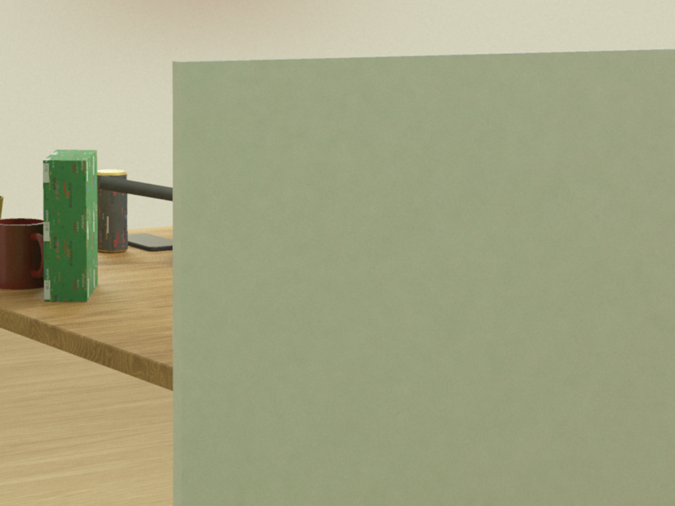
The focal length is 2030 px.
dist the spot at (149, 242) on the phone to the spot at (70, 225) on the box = 2 ft
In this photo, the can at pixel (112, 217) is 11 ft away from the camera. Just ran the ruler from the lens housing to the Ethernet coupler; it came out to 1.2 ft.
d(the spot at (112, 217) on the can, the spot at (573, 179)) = 3 ft
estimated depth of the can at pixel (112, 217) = 11 ft
